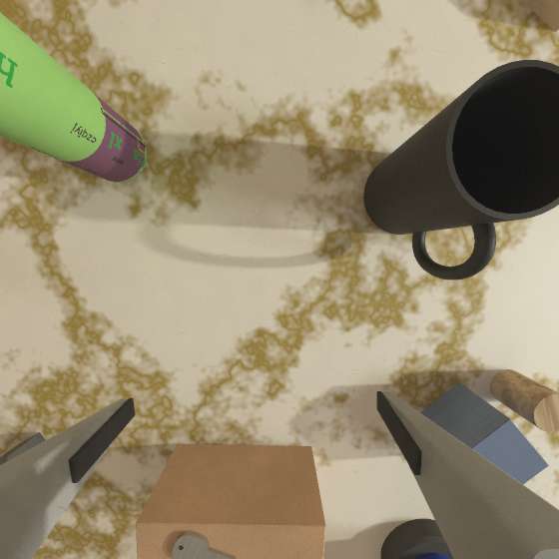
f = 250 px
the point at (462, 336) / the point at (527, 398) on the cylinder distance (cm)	6.7
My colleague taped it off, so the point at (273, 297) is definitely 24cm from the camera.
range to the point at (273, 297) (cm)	24
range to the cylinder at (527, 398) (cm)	21.7
